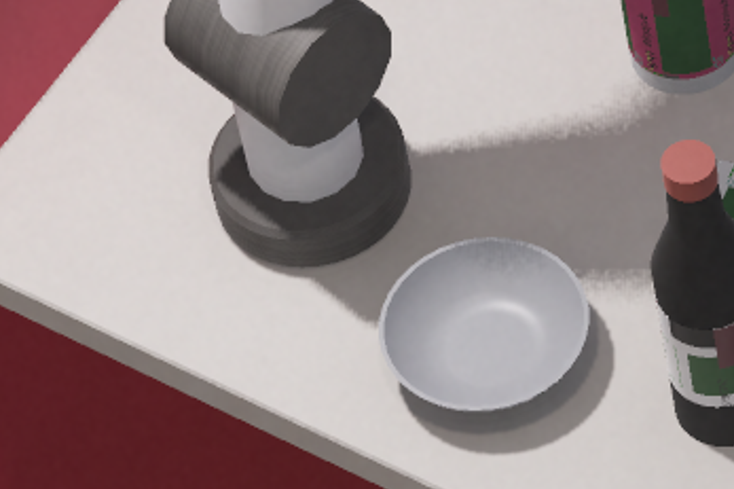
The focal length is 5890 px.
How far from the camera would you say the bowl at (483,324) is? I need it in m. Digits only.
3.45

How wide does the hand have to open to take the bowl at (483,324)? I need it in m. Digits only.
0.12

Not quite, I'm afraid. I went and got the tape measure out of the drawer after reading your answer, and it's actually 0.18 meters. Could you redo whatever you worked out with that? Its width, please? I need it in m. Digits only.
0.18

